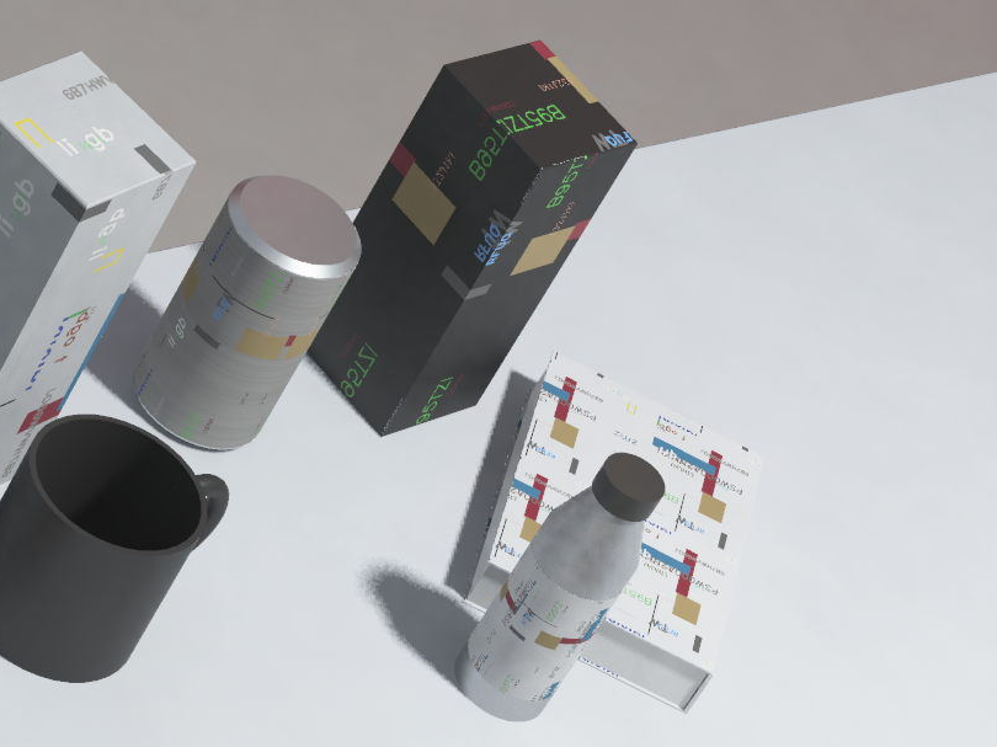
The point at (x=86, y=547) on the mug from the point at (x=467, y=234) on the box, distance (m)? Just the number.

0.29

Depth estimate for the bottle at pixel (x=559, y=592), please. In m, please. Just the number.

2.21

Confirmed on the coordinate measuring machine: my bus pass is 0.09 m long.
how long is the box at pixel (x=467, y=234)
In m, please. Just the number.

0.19

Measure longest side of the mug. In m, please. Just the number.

0.12

